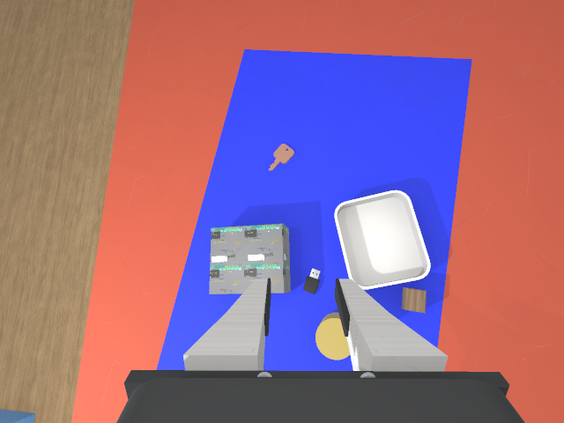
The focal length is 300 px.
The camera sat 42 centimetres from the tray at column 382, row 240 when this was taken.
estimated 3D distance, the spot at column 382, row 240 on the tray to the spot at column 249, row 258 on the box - 18.6 centimetres
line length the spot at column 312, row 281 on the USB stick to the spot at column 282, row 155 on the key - 20.1 centimetres
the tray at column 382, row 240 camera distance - 42 centimetres
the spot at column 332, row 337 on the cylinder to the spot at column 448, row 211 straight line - 23.5 centimetres
